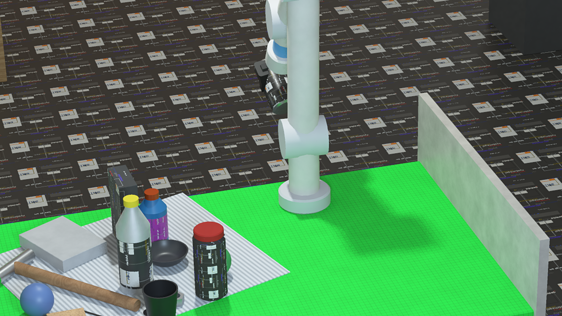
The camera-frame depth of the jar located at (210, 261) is 11 feet.
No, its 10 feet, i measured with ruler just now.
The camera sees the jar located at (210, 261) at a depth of 10 feet.
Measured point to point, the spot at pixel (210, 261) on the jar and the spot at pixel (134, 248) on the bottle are 0.5 feet apart.
